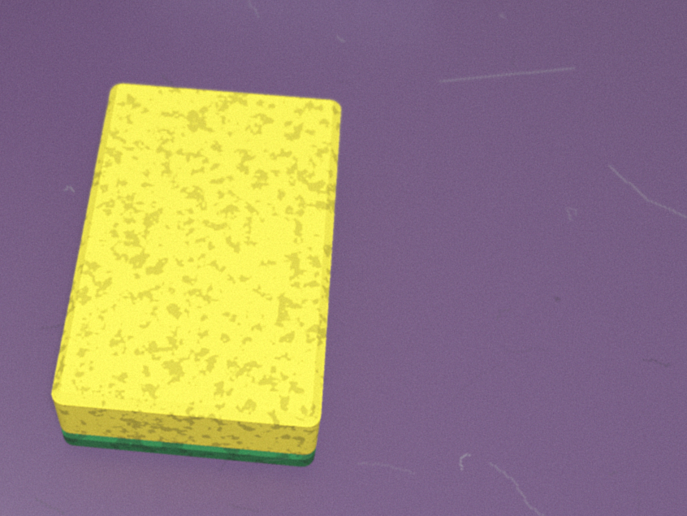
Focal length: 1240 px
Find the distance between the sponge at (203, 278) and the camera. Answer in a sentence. Measured from the camera, the sponge at (203, 278) is 276 millimeters away.
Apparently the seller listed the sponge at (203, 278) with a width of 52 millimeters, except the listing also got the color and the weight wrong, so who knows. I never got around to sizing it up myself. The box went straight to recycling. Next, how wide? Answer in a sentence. Edge to edge, the sponge at (203, 278) spans 57 millimeters.
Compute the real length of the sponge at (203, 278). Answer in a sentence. Along its longest axis, the sponge at (203, 278) measures 89 millimeters.
